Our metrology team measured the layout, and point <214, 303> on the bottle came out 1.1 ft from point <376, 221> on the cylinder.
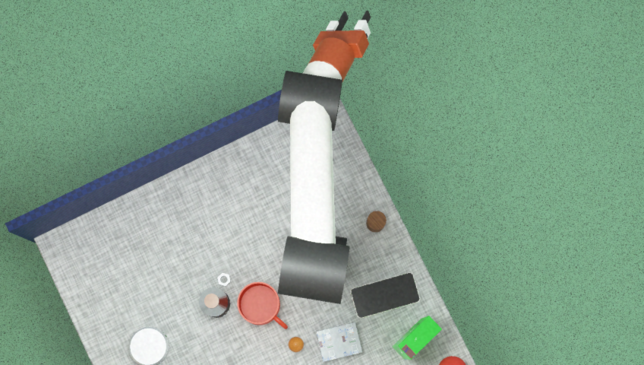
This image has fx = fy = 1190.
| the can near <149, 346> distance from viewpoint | 7.1 ft |
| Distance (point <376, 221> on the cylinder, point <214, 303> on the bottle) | 1.1 ft |
